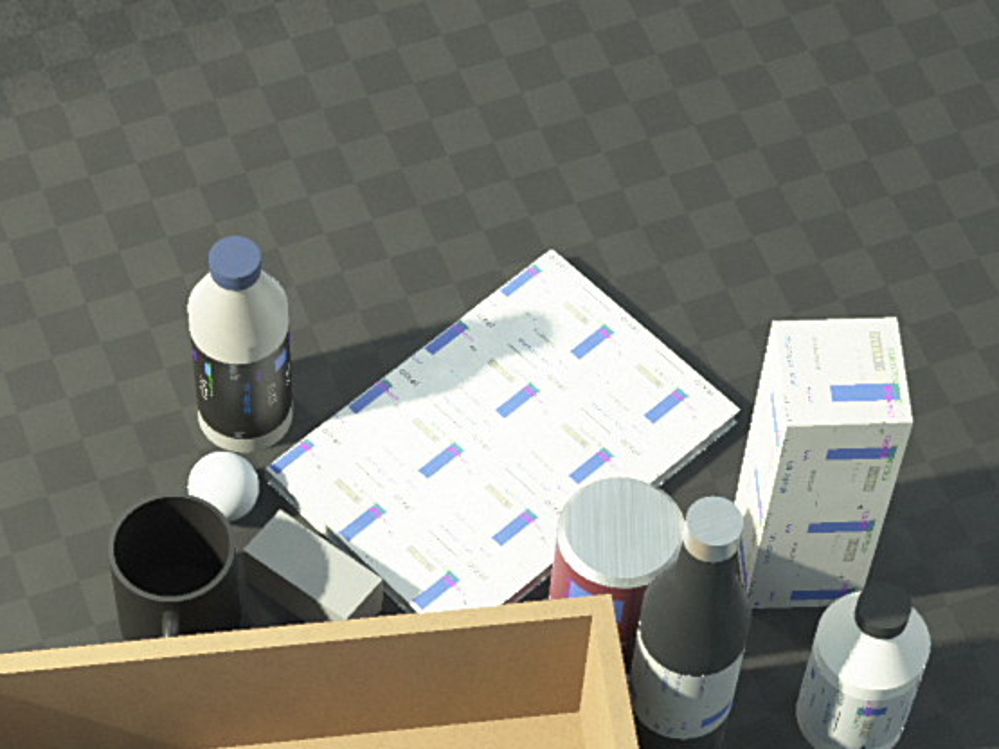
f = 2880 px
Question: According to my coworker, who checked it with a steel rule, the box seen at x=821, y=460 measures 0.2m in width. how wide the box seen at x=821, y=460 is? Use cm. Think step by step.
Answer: Actual size ~ 20.0 cm (given)
No estimate is needed, so the answer is 20.0 cm.
